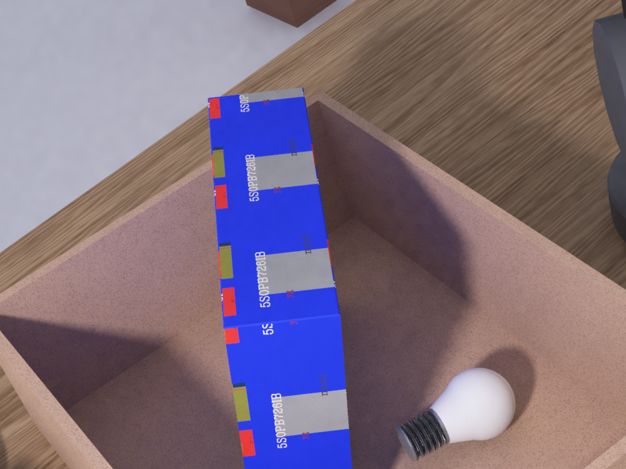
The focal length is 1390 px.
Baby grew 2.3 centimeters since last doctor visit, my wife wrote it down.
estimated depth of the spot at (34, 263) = 115.9 centimeters
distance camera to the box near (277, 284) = 76.3 centimeters
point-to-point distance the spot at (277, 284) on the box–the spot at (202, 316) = 29.9 centimeters
